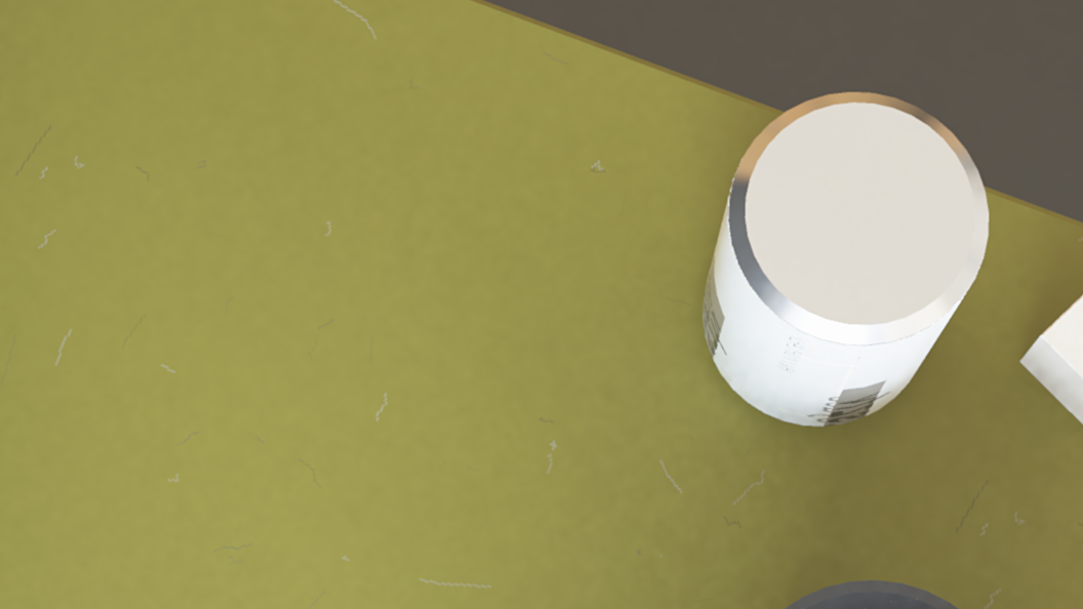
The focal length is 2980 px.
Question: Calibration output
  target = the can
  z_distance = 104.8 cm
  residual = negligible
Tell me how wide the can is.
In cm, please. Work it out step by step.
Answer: Depth ~ 104.8 cm (given)
Edges: (730, 190), (944, 325)
Apparent size = sqrt((944 - 730)**2 + (325 - 190)**2) = 253 px
True size = depth * apparent size / focal length = 104.8 * 253 / 2980 = 8.9 cm
